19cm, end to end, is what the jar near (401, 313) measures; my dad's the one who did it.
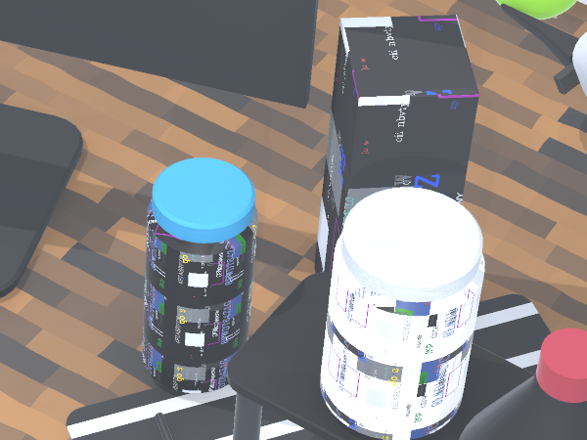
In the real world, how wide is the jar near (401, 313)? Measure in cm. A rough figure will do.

11

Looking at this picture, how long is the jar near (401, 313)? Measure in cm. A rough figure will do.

19

